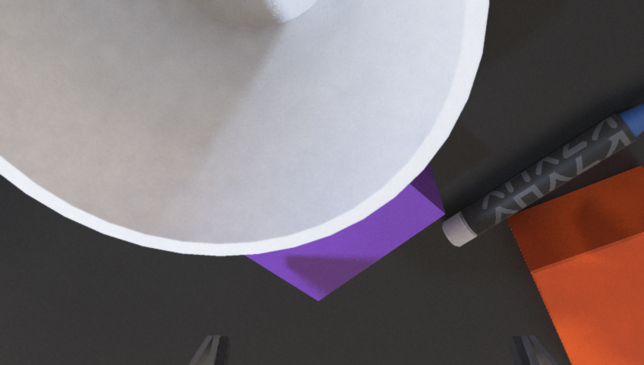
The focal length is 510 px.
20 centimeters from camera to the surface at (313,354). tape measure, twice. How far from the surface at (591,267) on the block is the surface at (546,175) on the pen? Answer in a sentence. A string stretched from the surface at (546,175) on the pen to the surface at (591,267) on the block would measure 2.7 centimeters.
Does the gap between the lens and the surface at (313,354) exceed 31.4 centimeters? no
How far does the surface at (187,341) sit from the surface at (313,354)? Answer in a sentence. The vector from the surface at (313,354) to the surface at (187,341) has a length of 4.8 centimeters.
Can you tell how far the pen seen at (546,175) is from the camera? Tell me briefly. The pen seen at (546,175) sits 13.9 centimeters from the camera.
